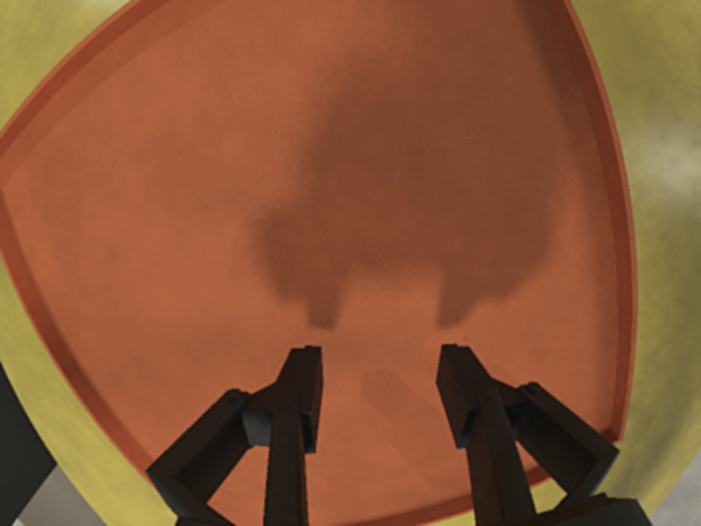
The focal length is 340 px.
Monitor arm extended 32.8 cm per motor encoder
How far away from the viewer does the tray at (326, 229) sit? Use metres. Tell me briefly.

Roughly 0.125 metres.

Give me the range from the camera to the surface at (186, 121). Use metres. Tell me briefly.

The surface at (186, 121) sits about 0.113 metres away.

